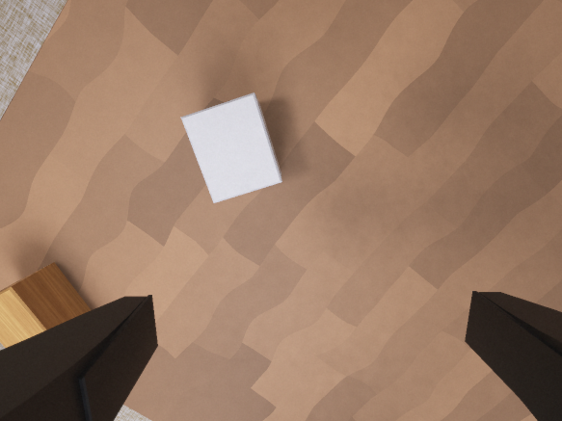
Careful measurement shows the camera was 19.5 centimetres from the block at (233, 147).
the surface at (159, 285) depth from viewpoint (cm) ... 28.1
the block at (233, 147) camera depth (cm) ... 19.5
